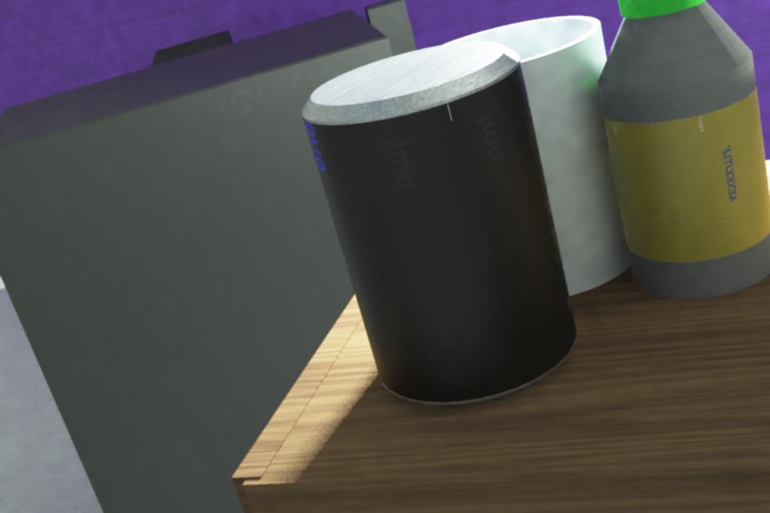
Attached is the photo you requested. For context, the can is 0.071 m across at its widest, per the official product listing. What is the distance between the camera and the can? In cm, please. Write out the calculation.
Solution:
True span = 7.1 cm (as stated)
Edge pixels: (343, 252), (549, 203)
Apparent span = √((549 - 343)² + (252 - 203)²) = 212 px
Focal length ≈ 1000 px
Distance from the camera = focal length · true span / apparent span = 1000 · 7.1 / 212 = 33.5 cm
